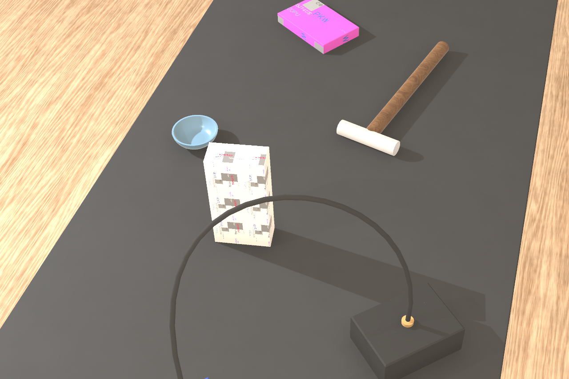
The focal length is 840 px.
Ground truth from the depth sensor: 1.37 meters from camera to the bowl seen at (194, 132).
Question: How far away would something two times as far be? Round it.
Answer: 2.74 meters.

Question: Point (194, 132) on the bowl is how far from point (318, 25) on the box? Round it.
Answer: 0.34 meters.

